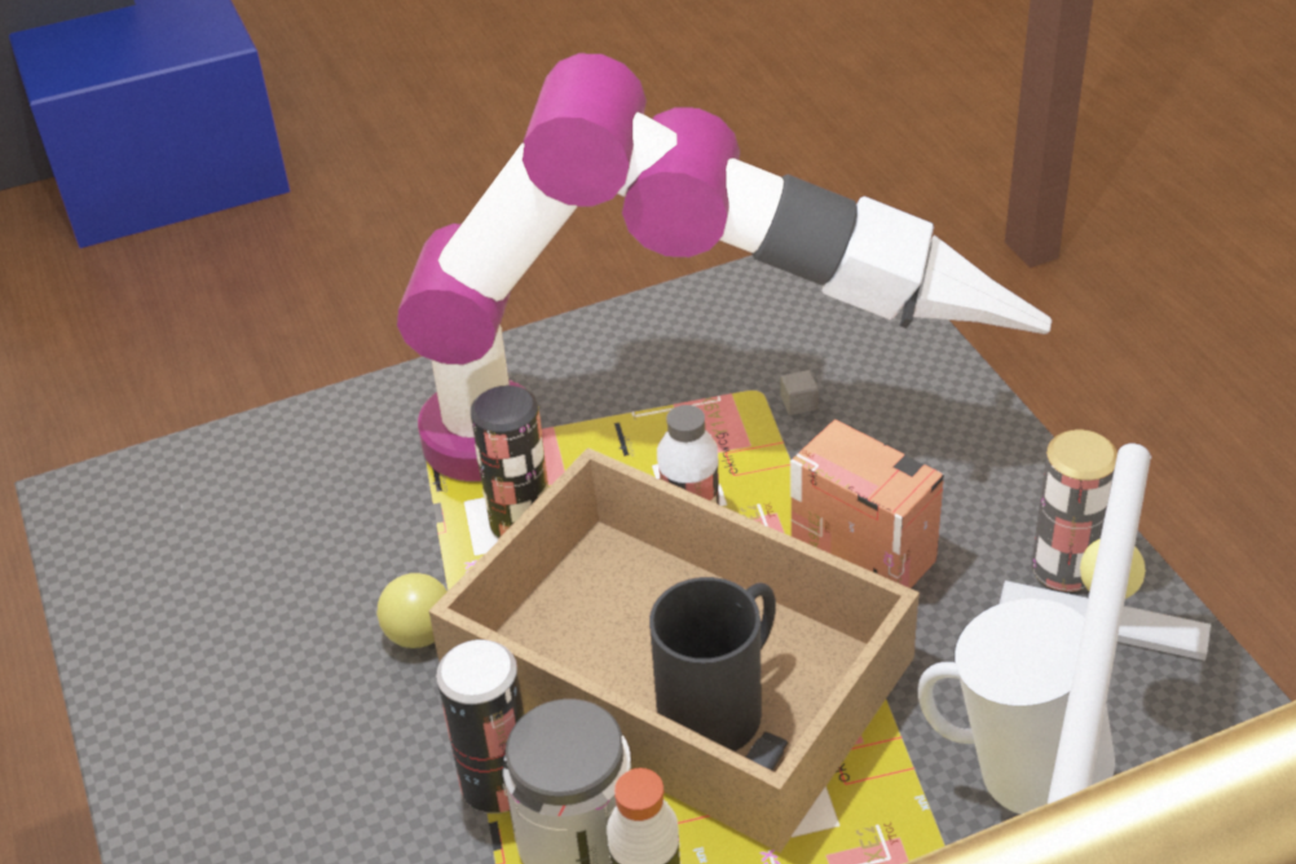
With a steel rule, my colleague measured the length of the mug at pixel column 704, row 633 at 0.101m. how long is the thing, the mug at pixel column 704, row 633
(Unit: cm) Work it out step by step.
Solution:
True size ~ 10.1 cm (as stated)
No estimate is needed, so the answer is 10.1 cm.
